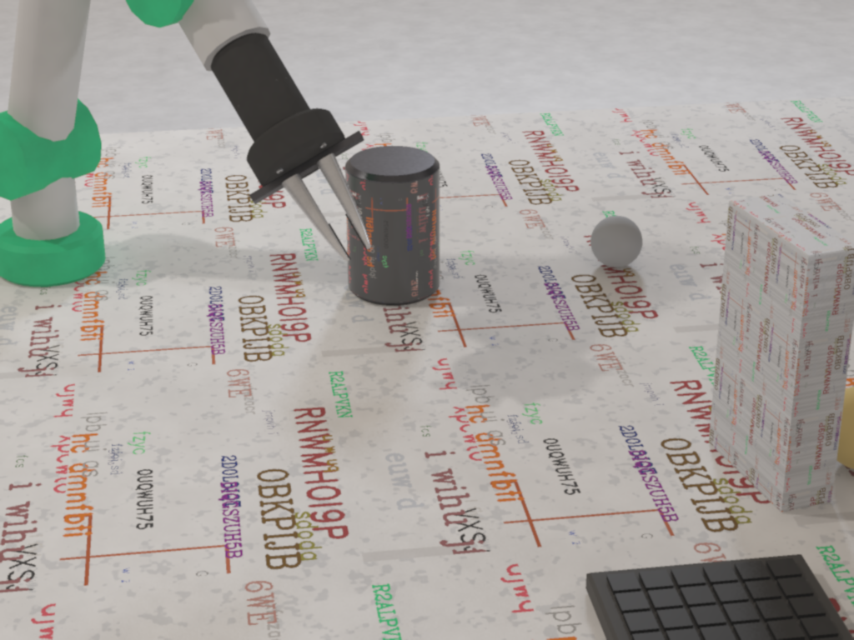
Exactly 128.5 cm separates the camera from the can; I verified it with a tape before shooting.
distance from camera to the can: 128.5 cm
